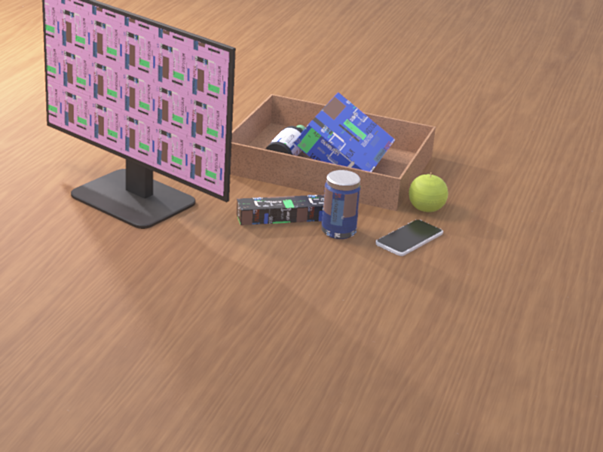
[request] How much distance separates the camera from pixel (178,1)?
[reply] 3.62m
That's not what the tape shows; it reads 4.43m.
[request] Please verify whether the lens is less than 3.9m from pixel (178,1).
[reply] No
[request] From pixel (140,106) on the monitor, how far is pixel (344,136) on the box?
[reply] 0.57m
